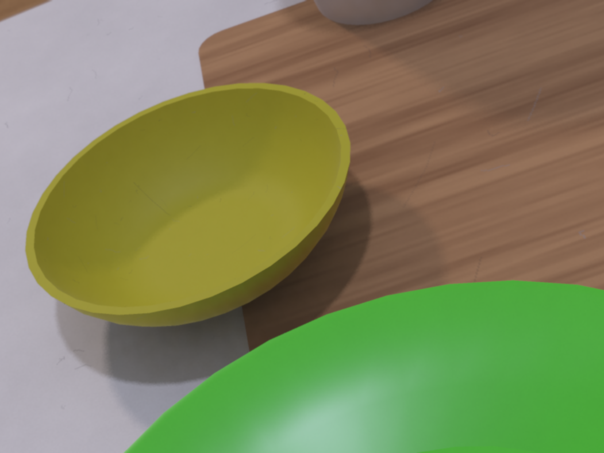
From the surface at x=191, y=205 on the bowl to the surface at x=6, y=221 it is 0.08 m.
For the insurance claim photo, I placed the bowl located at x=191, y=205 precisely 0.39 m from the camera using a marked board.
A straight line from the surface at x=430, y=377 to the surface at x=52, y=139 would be 0.21 m long.
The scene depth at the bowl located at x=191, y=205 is 0.39 m.
